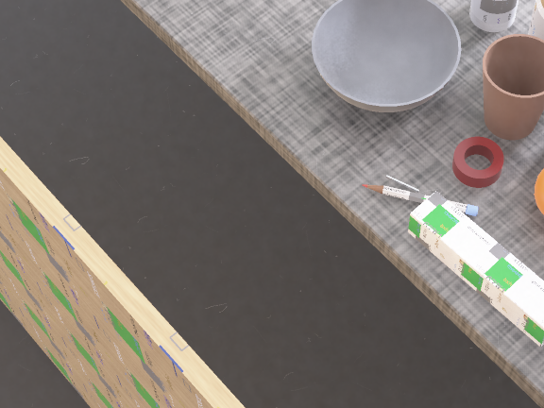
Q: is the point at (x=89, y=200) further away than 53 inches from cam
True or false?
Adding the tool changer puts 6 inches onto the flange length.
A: true
